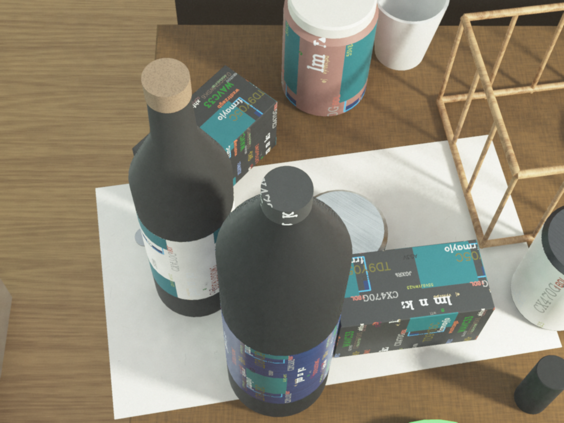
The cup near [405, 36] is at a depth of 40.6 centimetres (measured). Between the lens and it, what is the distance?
40.6 centimetres
